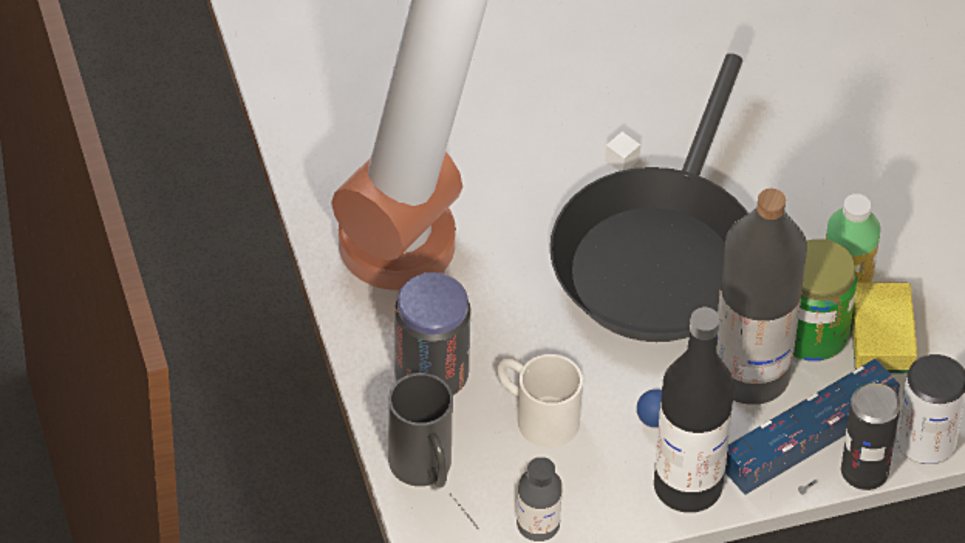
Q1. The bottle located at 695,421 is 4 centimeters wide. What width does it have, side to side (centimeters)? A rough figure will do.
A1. According to the information above, 4 centimeters.

